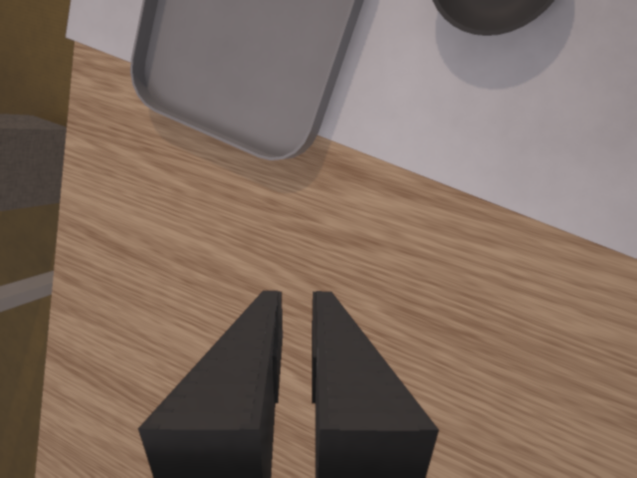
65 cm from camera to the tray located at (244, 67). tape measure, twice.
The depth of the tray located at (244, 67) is 65 cm.
